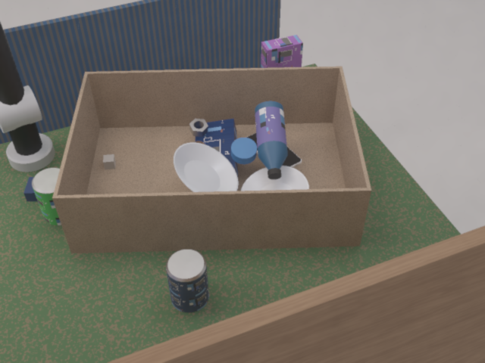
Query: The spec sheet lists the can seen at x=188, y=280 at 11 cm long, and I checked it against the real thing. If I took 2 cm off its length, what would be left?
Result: 9 cm.
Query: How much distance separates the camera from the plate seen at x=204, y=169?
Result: 119.1 cm.
